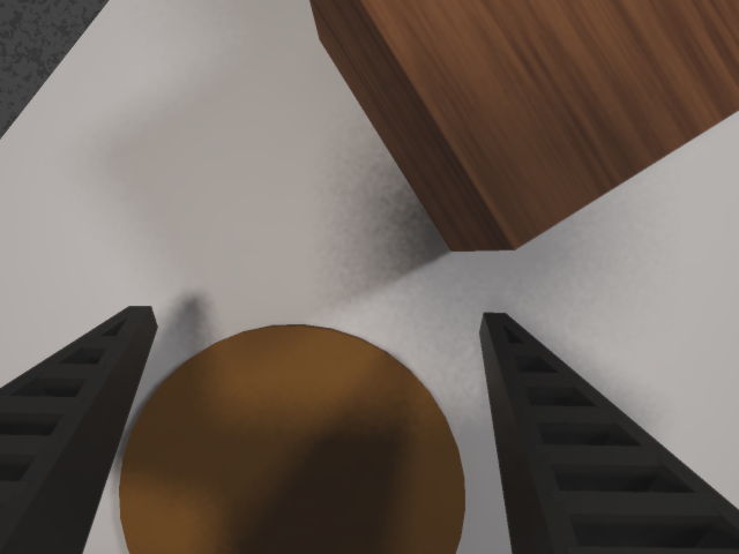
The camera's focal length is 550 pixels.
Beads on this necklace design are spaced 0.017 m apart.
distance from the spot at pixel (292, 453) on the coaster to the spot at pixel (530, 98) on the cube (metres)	0.099
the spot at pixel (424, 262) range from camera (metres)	0.138
